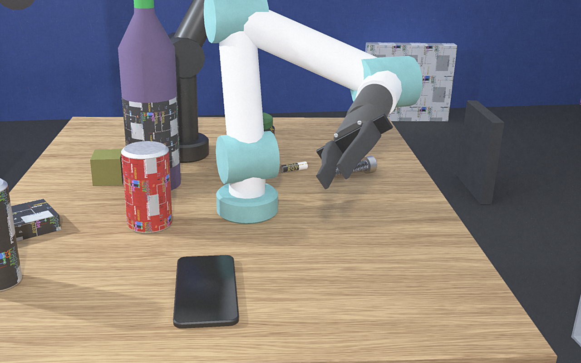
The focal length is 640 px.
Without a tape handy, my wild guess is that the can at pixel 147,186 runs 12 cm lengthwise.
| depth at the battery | 117 cm |
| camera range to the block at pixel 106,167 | 108 cm |
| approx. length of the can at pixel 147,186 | 13 cm |
